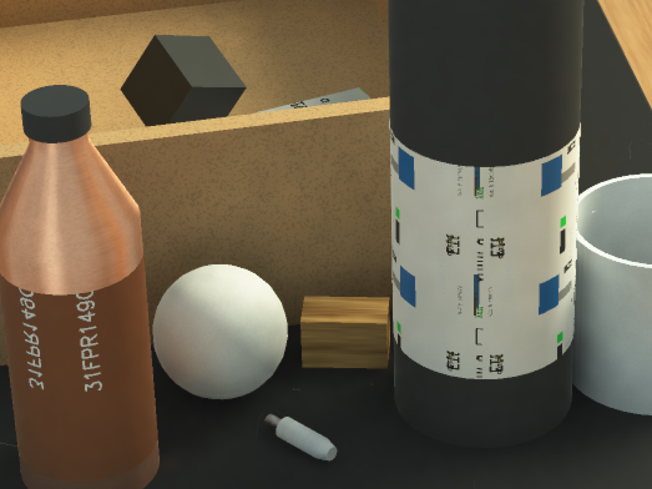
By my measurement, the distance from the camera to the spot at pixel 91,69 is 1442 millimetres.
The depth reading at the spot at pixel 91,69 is 1442 millimetres.
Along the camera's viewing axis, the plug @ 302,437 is 1103 millimetres out.
